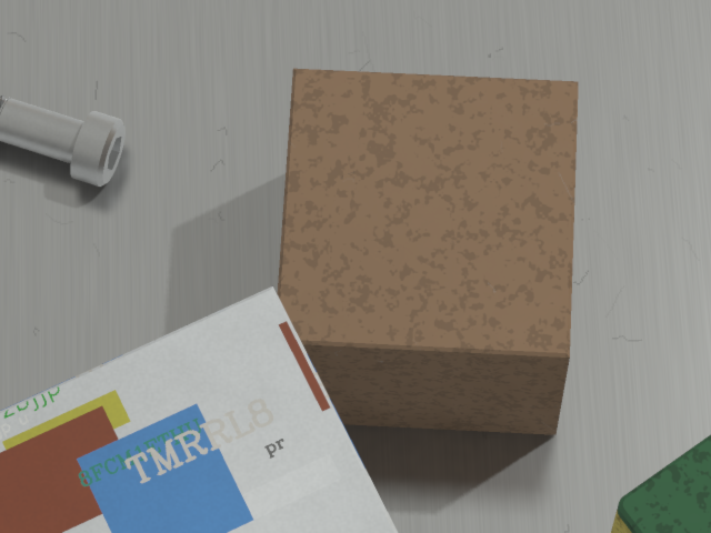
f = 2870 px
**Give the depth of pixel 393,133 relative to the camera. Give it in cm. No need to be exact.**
69 cm

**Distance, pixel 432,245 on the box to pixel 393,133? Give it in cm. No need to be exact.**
3 cm

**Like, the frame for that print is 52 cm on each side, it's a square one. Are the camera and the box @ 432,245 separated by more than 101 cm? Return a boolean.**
False

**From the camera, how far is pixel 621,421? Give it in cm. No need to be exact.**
73 cm

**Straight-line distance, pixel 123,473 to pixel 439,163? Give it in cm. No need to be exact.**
16 cm

